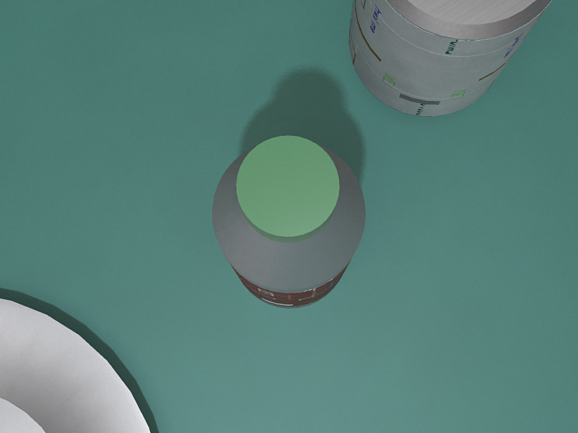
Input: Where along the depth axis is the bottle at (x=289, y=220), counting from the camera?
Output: 26 cm
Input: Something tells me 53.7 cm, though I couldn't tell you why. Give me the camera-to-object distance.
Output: 26 cm
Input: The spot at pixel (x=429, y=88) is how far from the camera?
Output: 38.1 cm
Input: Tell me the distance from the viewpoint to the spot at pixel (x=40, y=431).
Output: 40 cm
